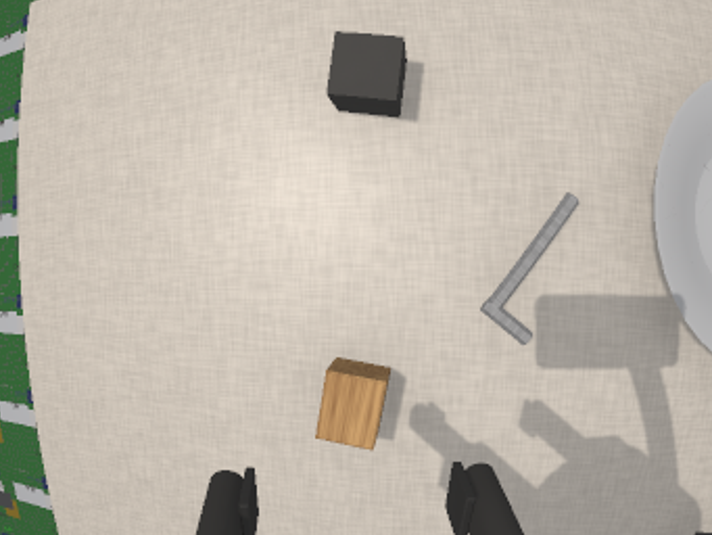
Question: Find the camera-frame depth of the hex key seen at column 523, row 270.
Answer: 26.2 cm

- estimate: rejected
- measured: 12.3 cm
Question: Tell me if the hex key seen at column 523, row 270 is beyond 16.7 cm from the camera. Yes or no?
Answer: no

